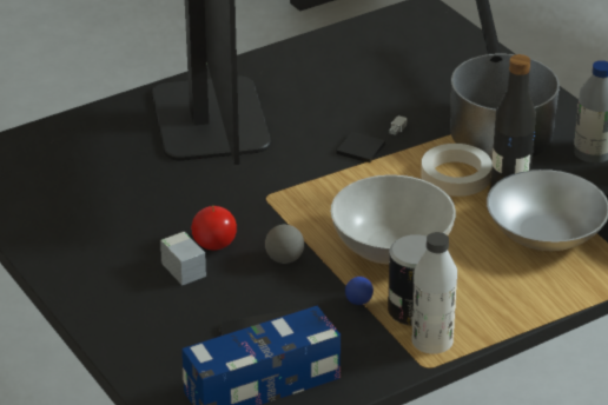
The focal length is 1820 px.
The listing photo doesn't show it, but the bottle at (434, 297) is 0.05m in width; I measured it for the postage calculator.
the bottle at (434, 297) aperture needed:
0.05m.
